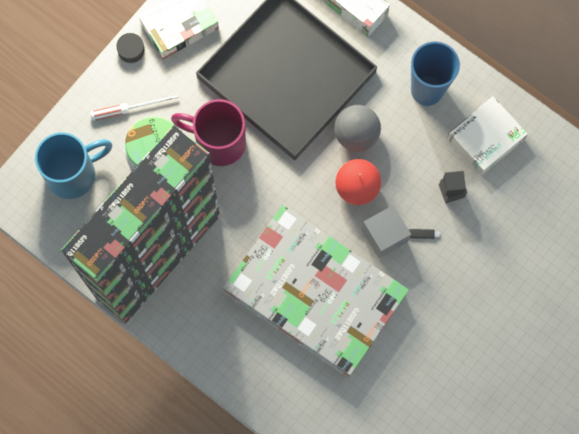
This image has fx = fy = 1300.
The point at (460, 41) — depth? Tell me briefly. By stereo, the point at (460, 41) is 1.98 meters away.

Measured from the camera, the point at (460, 41) is 1.98 meters away.

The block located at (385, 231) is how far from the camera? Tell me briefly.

The block located at (385, 231) is at a depth of 1.38 meters.

